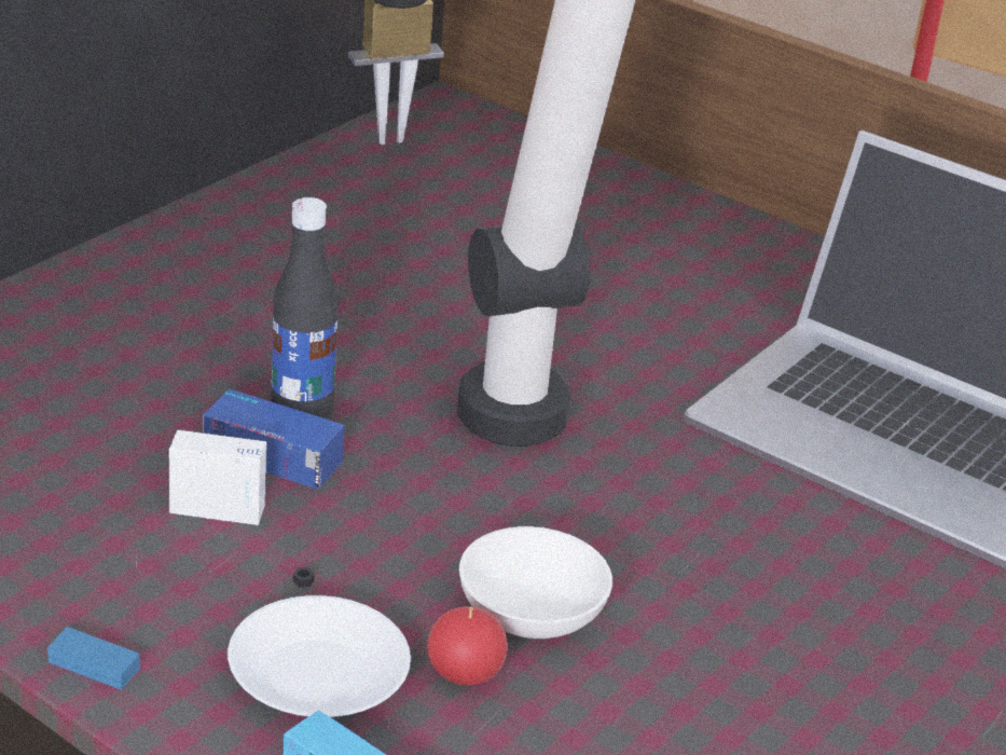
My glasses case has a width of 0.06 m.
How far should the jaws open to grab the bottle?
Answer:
0.06 m
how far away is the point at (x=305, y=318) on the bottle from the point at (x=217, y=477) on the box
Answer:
0.17 m
